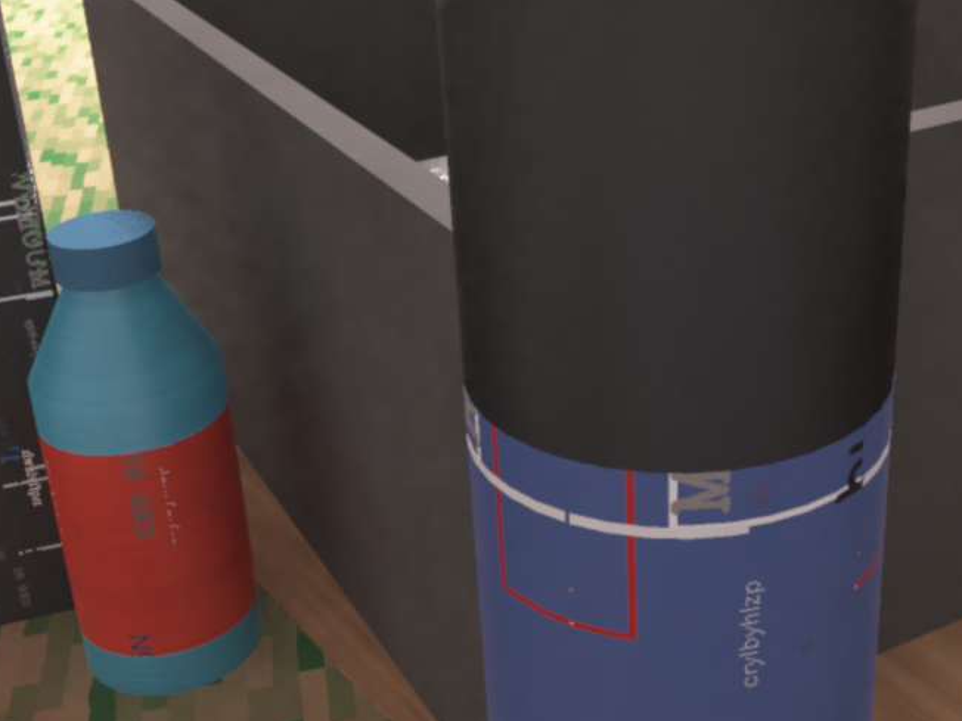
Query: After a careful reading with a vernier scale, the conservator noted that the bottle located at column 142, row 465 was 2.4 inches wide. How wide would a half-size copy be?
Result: It works out to 1.2 inches.
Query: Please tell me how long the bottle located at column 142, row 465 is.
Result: It's 6.6 inches long.
